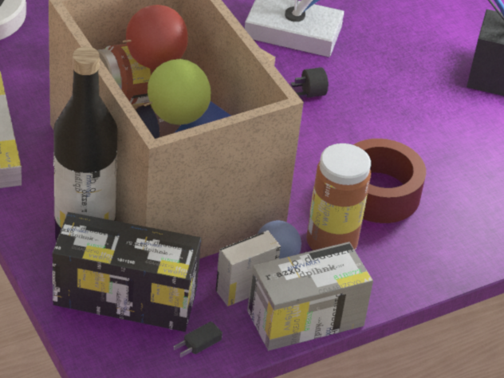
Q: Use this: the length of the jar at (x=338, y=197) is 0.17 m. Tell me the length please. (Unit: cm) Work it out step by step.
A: Physical size = 17.0 cm (as stated)
Answer: 17.0 cm
